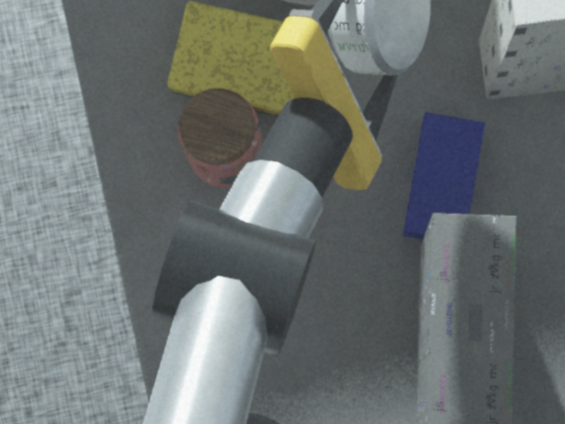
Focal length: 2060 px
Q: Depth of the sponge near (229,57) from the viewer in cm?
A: It's roughly 169 centimetres from the lens.
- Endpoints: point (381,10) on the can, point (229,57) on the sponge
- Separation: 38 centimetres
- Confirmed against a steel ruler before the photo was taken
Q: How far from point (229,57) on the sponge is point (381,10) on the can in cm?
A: I get 38 centimetres.
